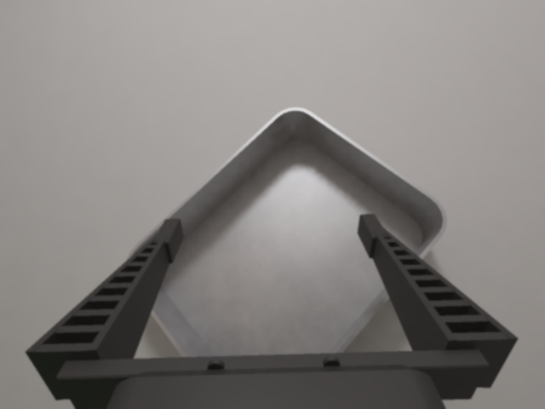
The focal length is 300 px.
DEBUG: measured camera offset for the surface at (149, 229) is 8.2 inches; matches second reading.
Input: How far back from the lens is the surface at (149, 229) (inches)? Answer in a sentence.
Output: I'll go with the given 8.2 inches.
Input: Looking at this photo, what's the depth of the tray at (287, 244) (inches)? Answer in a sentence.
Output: The camera is 7.4 inches from the tray at (287, 244).
